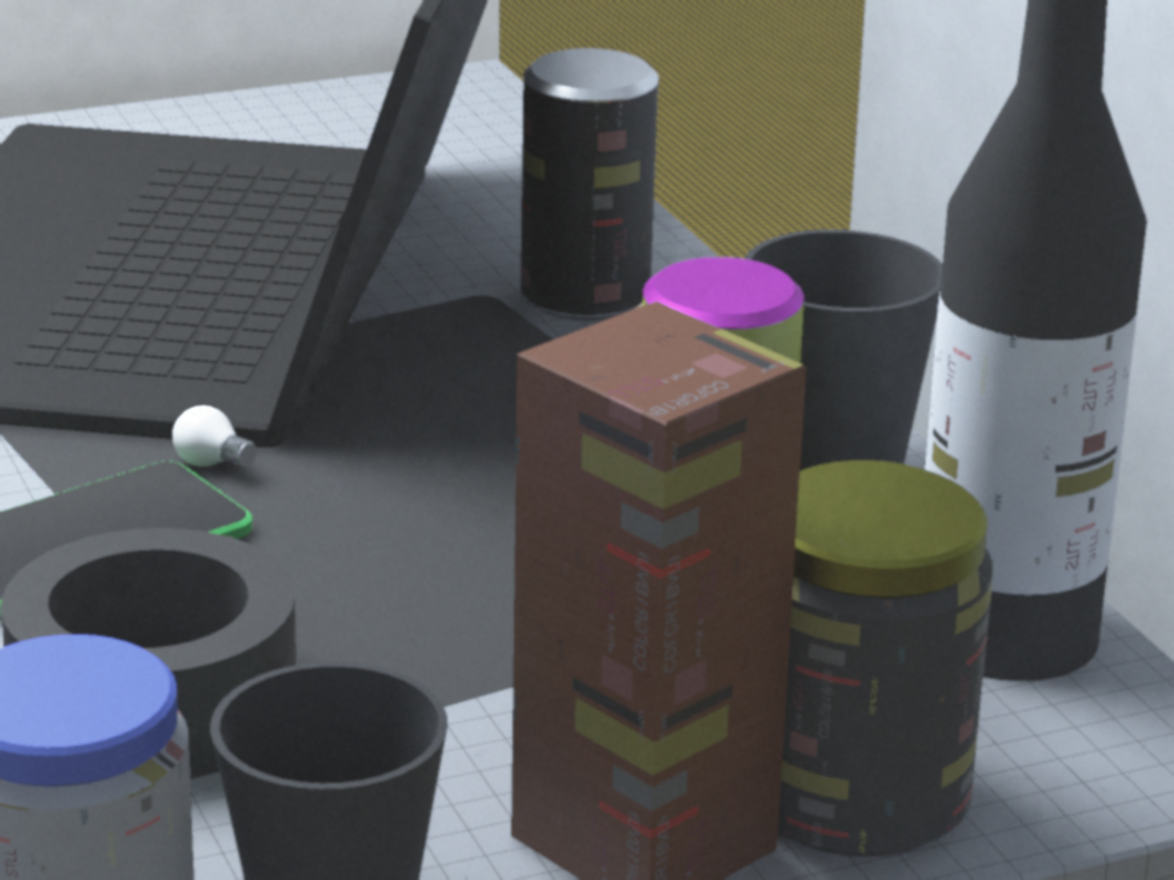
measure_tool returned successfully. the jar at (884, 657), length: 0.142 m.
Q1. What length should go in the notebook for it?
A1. 0.142 m

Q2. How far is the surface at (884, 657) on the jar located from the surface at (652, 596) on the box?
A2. 0.099 m

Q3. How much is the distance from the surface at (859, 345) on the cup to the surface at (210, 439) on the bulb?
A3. 0.291 m

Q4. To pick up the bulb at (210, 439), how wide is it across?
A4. 0.029 m

